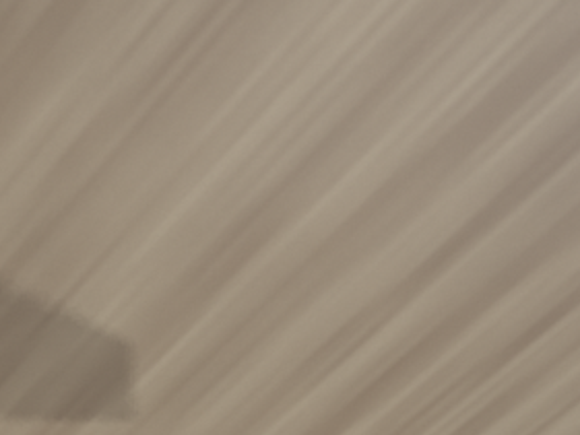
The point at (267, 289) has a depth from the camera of 5.1 inches.
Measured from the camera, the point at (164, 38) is 4.3 inches away.
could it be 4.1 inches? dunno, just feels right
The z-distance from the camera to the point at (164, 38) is 4.3 inches.
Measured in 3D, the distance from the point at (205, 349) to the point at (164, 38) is 2.1 inches.
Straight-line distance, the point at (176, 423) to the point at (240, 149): 2.1 inches.
